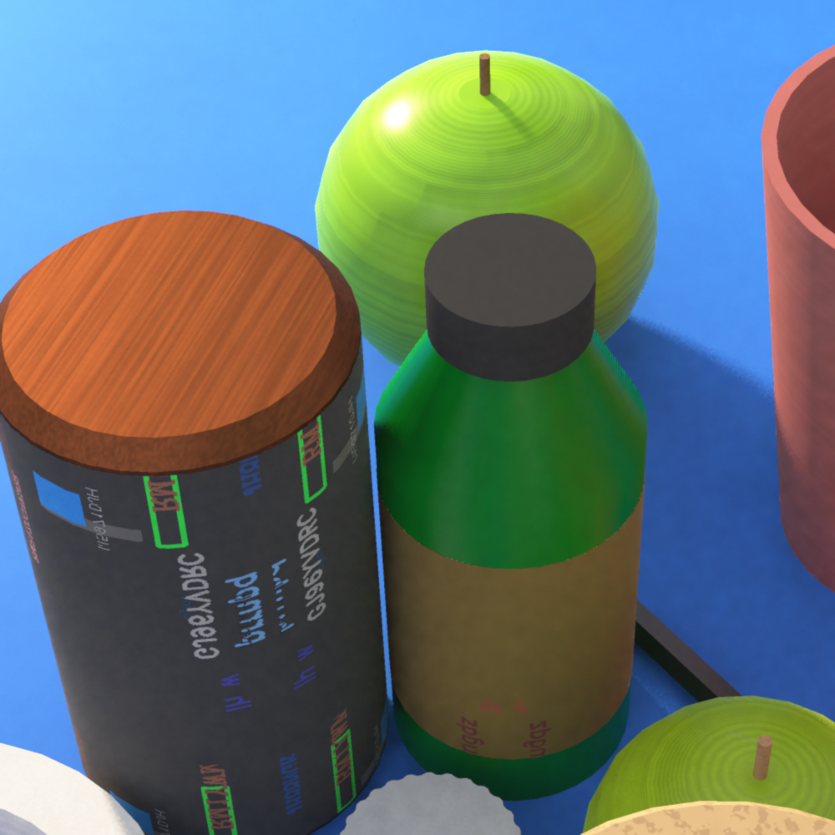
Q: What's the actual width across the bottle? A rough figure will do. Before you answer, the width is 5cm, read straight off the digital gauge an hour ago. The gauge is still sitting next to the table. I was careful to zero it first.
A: 5cm
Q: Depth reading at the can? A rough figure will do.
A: 35cm
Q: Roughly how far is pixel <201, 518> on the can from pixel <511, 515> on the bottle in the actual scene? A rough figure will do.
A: 6cm
